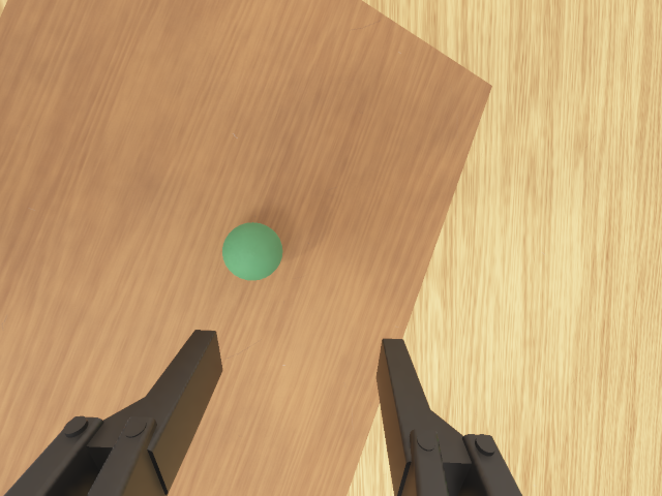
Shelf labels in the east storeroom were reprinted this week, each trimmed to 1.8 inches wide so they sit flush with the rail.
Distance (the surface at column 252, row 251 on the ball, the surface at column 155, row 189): 4 inches
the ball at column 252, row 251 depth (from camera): 7 inches
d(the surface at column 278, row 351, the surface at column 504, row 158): 11 inches
